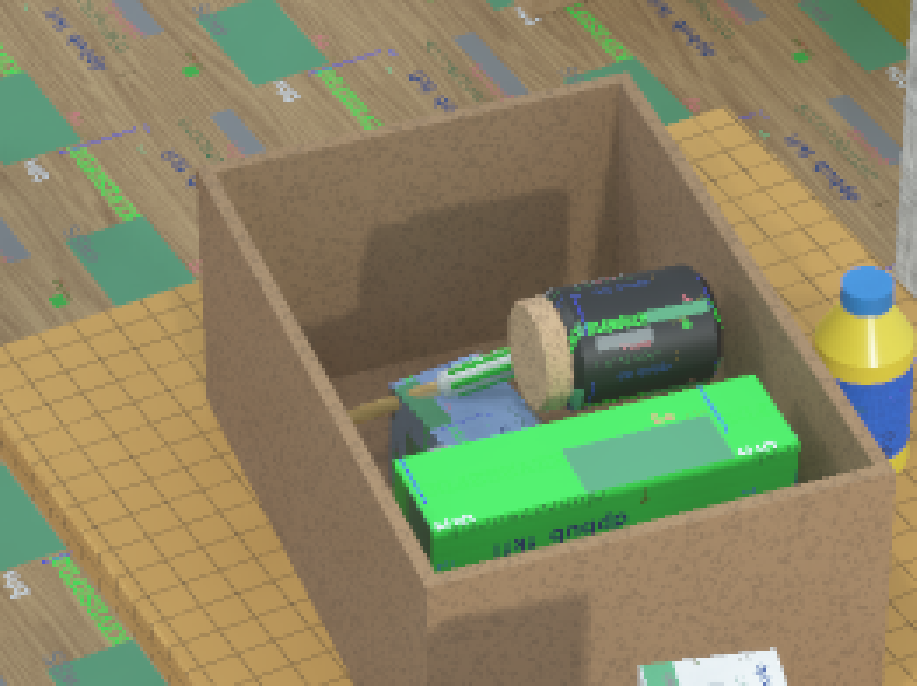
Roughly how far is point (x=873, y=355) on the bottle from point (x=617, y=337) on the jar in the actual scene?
0.6 feet
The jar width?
0.2 feet
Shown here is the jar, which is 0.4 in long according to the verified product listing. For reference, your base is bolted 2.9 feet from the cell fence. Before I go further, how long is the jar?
That 0.4 in doesn't fit this picture. I'd estimate 0.4 feet.
